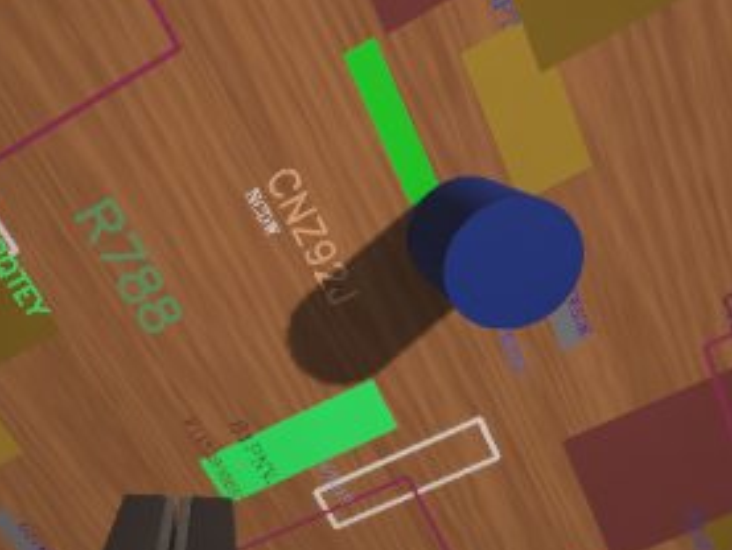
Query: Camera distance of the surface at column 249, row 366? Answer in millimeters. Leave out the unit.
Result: 205
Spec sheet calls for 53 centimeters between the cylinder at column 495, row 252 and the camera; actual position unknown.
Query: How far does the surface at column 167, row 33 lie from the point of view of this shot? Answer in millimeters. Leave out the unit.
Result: 173
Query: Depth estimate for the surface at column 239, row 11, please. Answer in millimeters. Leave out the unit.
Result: 175
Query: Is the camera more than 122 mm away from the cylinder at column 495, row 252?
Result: Yes.
